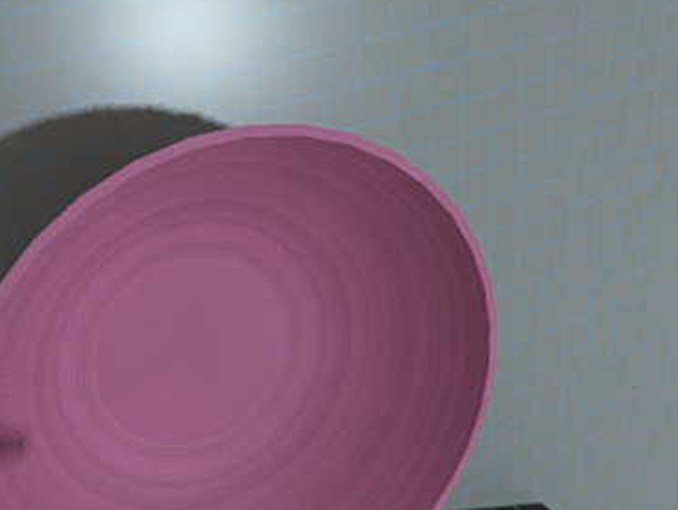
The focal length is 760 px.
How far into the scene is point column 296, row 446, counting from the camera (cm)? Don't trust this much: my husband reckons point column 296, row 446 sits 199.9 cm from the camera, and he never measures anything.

29.1

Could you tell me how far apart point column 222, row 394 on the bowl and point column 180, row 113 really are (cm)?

10.3

